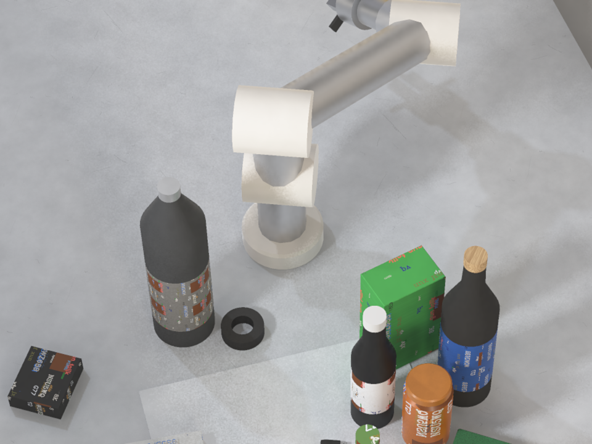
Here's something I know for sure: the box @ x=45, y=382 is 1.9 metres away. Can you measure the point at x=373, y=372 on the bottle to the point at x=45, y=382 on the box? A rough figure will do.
about 0.3 metres
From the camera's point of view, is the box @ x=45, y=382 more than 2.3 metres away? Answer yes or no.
no
